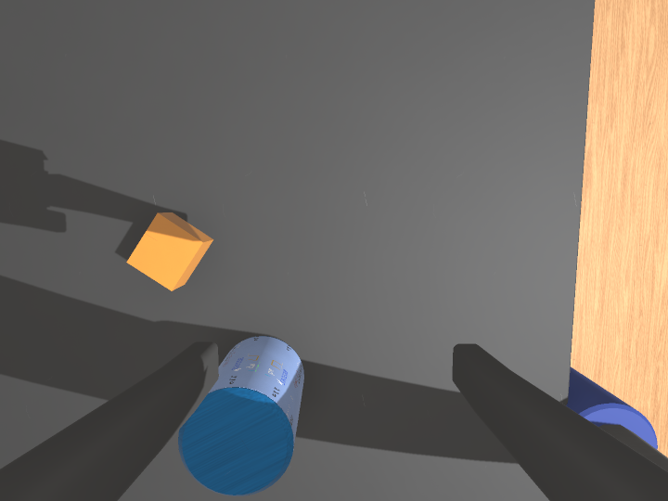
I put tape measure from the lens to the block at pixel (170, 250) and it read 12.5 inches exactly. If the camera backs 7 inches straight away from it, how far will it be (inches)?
19.5 inches.

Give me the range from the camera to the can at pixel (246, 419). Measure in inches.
9.8 inches.

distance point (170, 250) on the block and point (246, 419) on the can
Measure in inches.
5.8 inches.

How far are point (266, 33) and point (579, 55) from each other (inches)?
10.4 inches.

